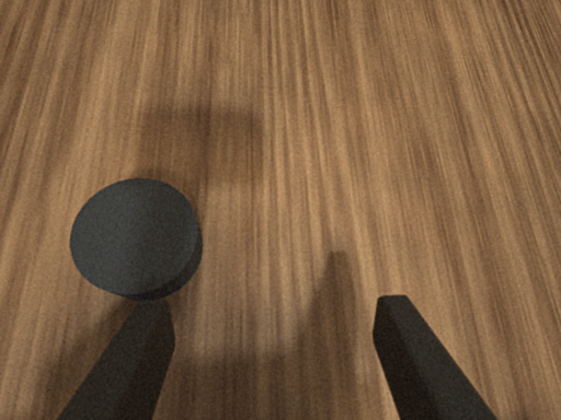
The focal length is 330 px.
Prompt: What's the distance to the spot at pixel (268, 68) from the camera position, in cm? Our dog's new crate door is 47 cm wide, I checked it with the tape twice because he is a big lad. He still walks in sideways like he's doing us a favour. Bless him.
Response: 15.3

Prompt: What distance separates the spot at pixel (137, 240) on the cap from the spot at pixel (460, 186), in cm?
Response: 13

